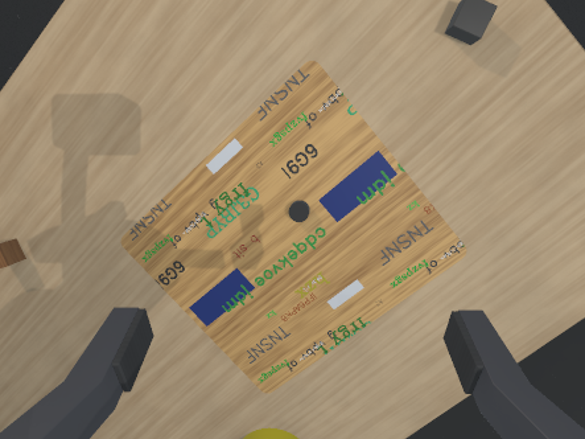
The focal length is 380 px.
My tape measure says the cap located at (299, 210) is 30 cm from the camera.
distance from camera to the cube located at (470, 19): 24.5 cm
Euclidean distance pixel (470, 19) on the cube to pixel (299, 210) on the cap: 17.5 cm
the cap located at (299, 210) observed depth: 30 cm
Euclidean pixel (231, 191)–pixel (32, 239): 19.2 cm
